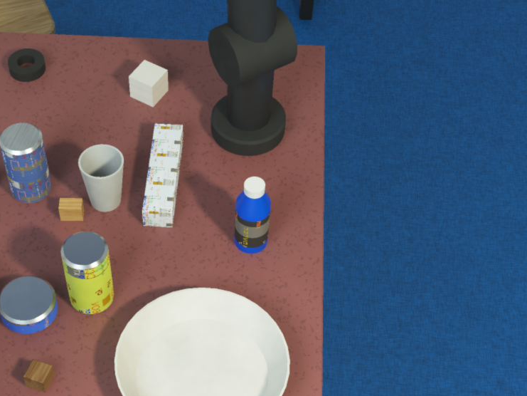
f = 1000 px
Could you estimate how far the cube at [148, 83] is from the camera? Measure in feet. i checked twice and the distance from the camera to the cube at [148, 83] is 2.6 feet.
2.6 feet.
